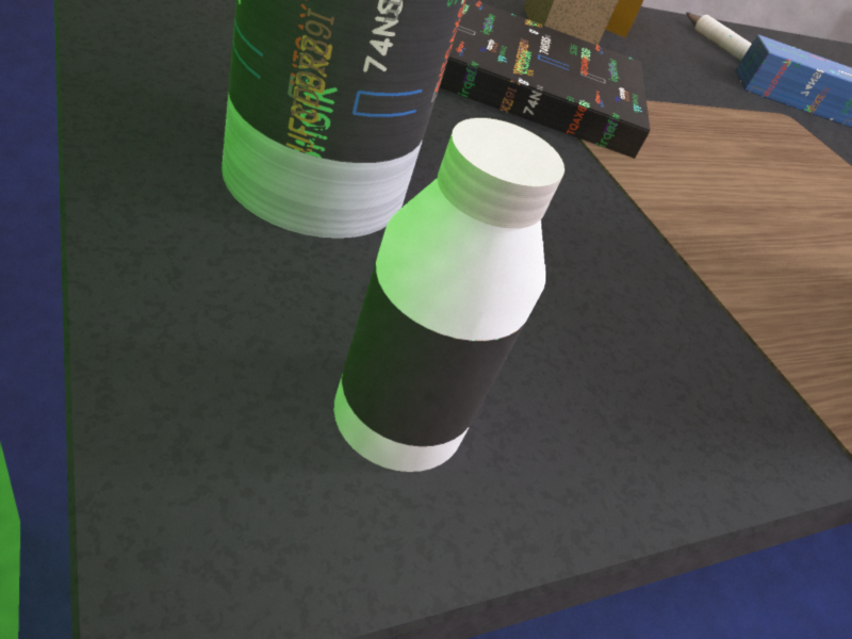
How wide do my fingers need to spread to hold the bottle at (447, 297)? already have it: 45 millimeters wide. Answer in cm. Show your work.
True span: about 4.5 cm, as given
Answer: 4.5 cm
